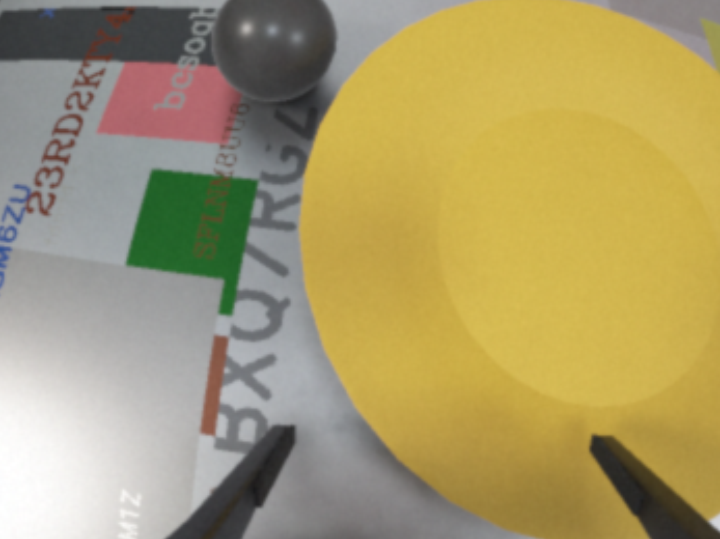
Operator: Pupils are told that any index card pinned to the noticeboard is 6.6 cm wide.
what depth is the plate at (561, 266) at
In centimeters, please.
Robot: 16.6
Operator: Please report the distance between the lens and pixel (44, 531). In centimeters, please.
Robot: 13.6
